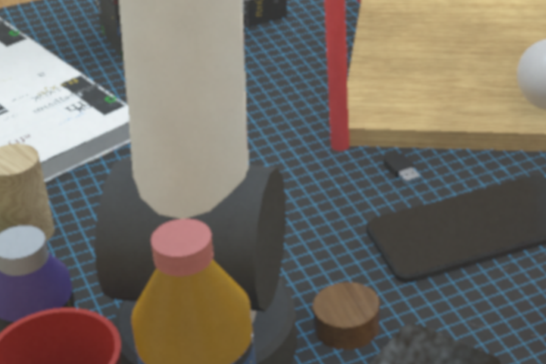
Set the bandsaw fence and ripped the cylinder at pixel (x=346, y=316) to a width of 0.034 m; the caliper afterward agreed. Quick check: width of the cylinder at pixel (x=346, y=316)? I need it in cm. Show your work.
Physical size: about 3.4 cm (your figure)
No estimate is needed, so the answer is 3.4 cm.
